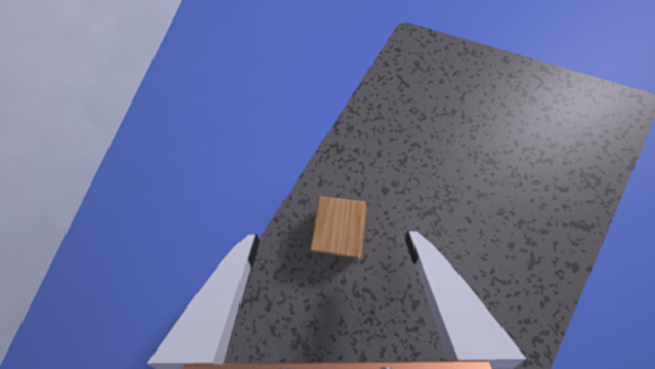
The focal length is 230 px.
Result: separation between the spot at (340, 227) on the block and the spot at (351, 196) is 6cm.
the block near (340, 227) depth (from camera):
21cm
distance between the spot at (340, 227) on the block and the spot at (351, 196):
6cm
